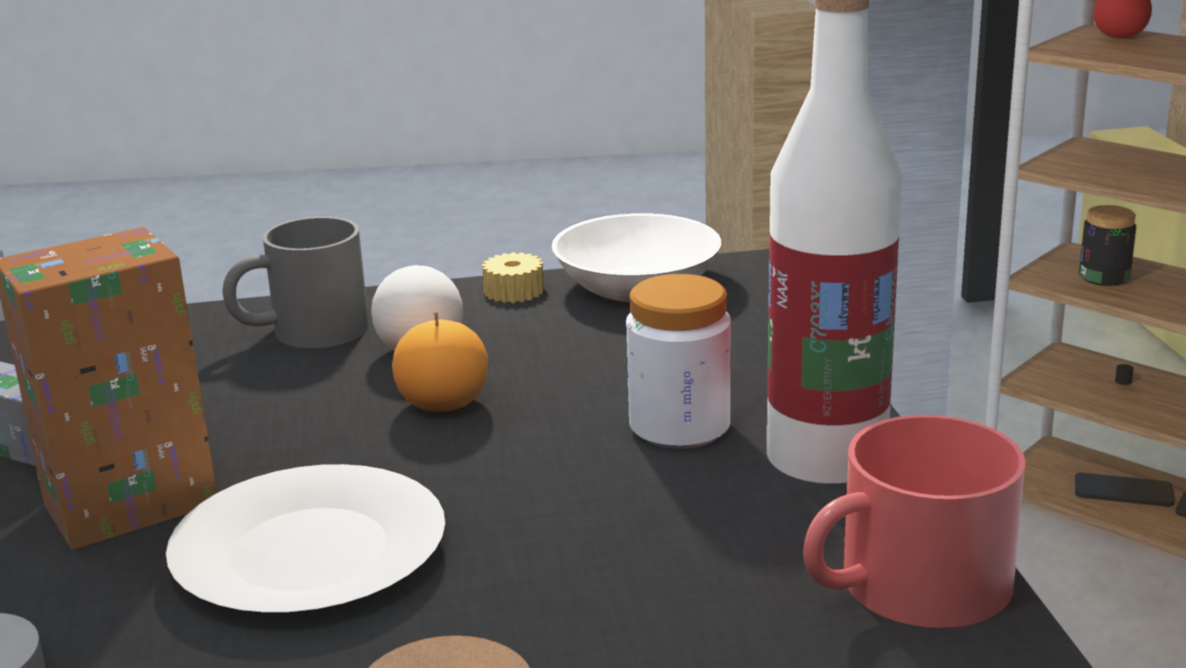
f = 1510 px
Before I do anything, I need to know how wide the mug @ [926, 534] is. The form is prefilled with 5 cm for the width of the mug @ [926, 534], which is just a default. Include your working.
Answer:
Distance ≈ 77.8 cm
Endpoints: (821, 510), (1018, 529)
Size in the image = √((1018 - 821)² + (529 - 510)²) = 198 px
Actual size = distance × size in the image / focal length = 77.8 × 198 / 1510 = 10.2 cm
